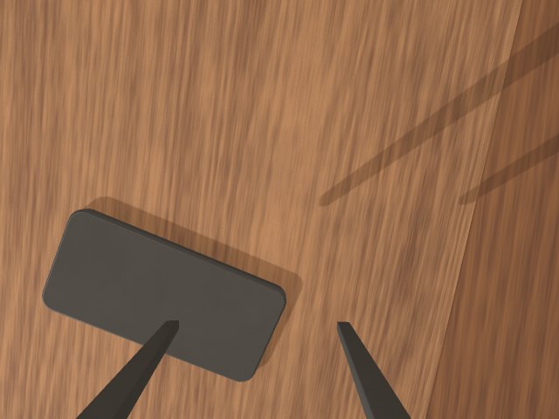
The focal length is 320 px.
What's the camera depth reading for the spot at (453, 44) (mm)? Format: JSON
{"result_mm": 196}
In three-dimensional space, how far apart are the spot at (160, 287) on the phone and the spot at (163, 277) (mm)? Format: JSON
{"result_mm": 7}
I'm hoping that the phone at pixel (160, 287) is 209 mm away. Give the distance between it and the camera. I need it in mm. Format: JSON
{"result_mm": 203}
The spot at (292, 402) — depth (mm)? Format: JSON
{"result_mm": 224}
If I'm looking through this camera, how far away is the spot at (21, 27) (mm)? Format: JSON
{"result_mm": 190}
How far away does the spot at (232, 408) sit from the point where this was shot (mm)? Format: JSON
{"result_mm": 224}
